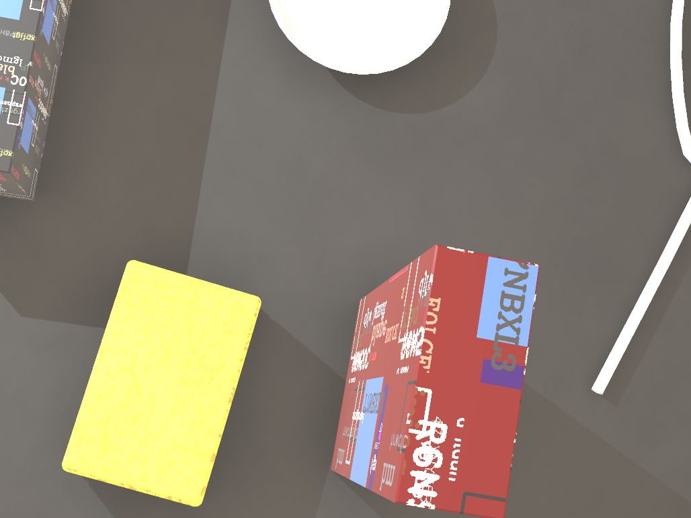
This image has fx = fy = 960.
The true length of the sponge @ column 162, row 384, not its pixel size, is 4.4 inches.
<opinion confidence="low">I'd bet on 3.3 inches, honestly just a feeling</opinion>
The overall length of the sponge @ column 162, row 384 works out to 4.4 inches.
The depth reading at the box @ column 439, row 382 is 13.8 inches.
